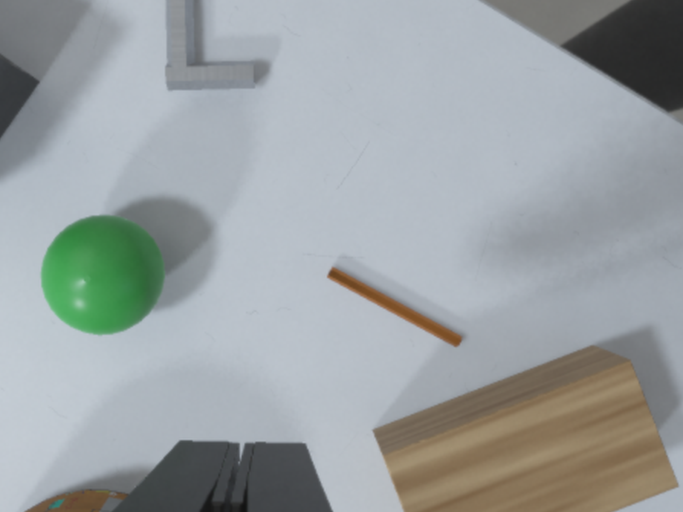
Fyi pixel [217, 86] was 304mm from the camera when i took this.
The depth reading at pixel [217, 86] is 304mm.
